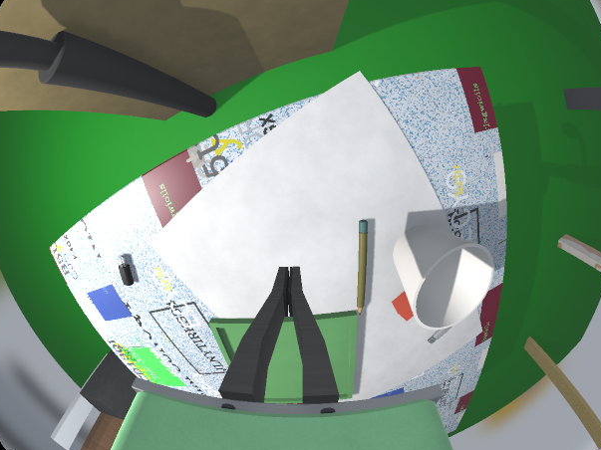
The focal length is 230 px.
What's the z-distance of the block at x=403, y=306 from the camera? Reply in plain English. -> The depth is 25 centimeters.
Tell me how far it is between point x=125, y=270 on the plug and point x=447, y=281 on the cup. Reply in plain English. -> Roughly 40 centimeters.
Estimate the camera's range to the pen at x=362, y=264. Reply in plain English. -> I'd estimate 24 centimeters.
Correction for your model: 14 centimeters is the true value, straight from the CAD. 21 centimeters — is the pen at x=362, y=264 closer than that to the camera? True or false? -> True
